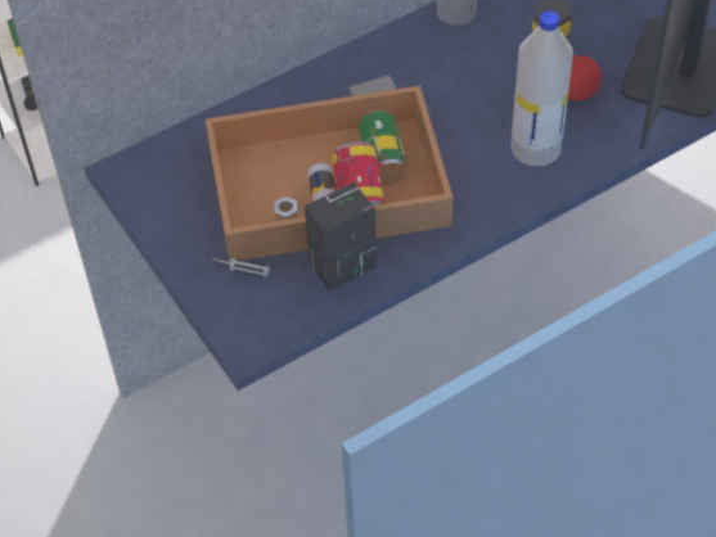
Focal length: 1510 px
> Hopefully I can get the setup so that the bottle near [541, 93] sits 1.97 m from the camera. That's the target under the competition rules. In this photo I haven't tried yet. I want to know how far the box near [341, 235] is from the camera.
2.39 m, roughly.
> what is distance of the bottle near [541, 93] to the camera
It's roughly 2.49 m from the lens.
